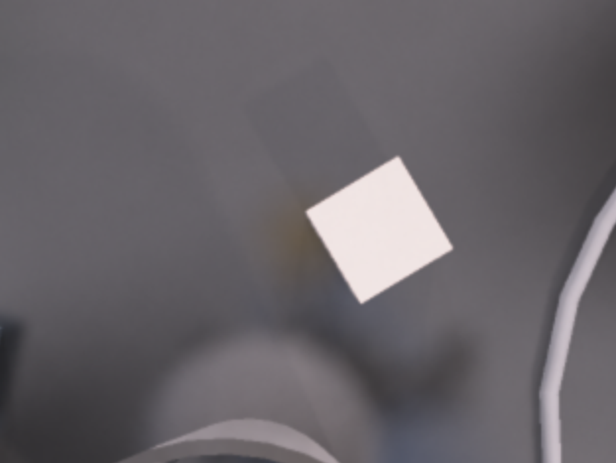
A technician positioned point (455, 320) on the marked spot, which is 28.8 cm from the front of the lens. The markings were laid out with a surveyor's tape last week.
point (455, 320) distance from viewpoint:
28.8 cm.
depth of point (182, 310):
28.7 cm.
